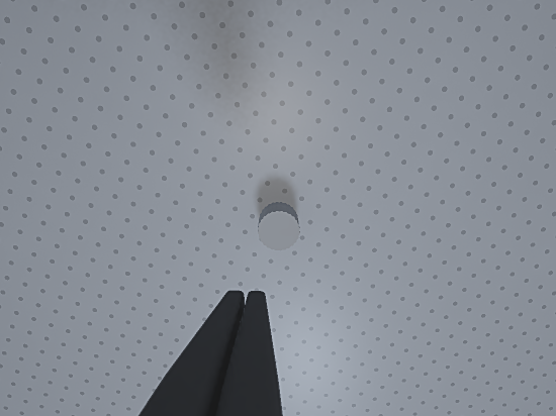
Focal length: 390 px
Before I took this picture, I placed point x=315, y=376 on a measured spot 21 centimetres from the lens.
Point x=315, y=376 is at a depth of 21 centimetres.
